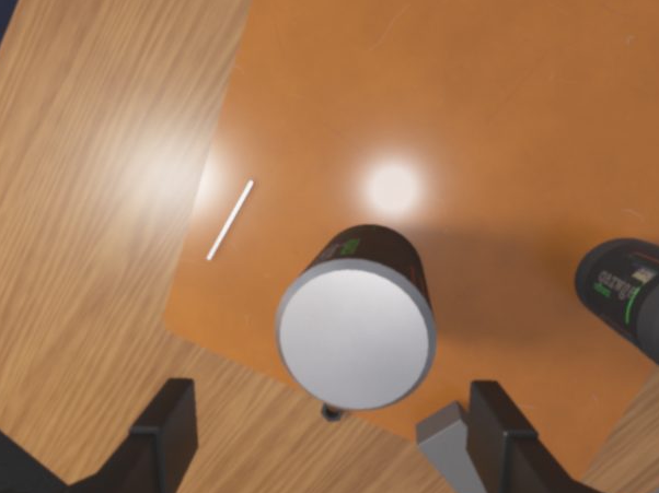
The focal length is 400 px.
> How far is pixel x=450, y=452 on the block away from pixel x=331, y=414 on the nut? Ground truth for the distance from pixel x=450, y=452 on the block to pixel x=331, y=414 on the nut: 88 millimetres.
88 millimetres
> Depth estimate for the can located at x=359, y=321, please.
175 millimetres
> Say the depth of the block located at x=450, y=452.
274 millimetres
